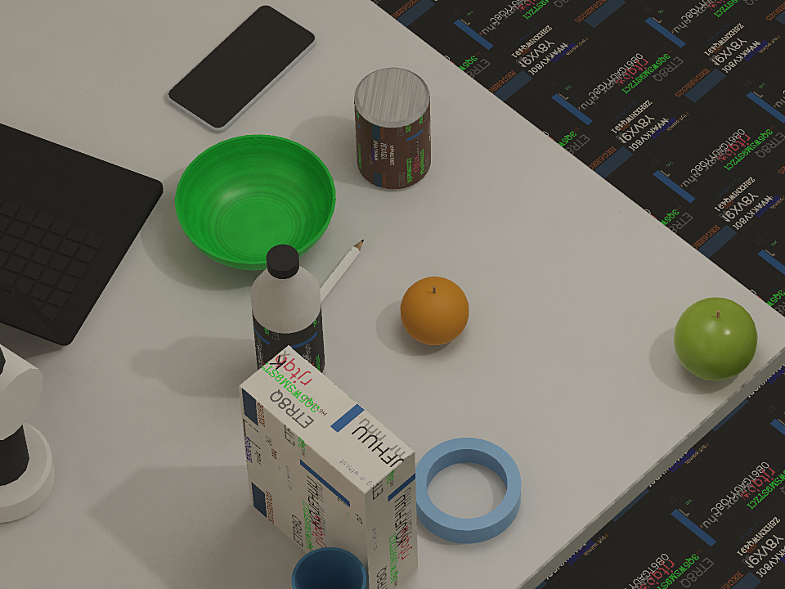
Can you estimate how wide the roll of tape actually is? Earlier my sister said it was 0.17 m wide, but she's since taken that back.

0.1 m.

